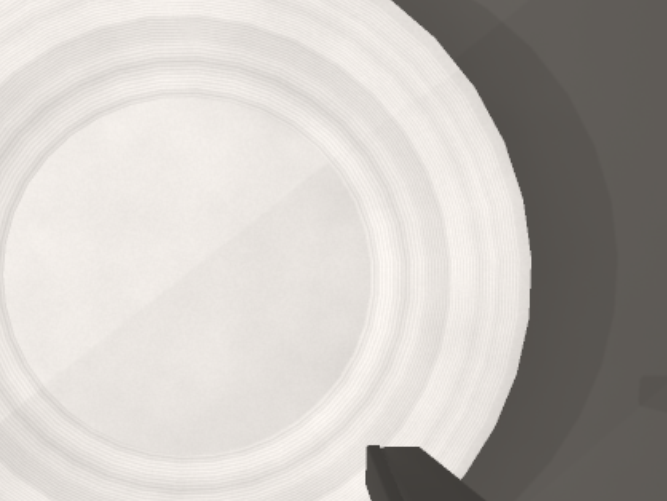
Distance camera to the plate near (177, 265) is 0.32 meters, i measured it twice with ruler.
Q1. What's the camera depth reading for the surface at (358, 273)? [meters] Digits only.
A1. 0.329

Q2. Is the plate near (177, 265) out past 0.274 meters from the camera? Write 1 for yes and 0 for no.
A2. 1

